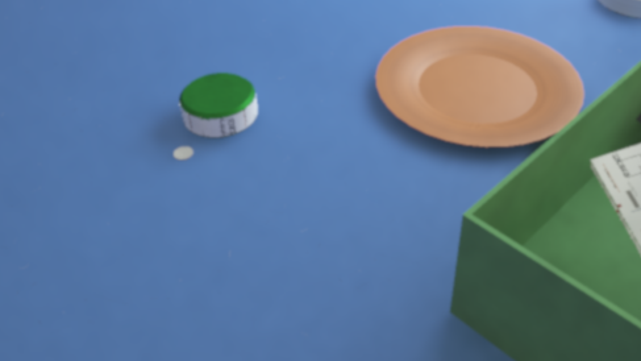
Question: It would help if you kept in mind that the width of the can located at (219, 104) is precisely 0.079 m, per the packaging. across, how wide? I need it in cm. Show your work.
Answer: Physical span ≈ 7.9 cm (given)
Answer: 7.9 cm
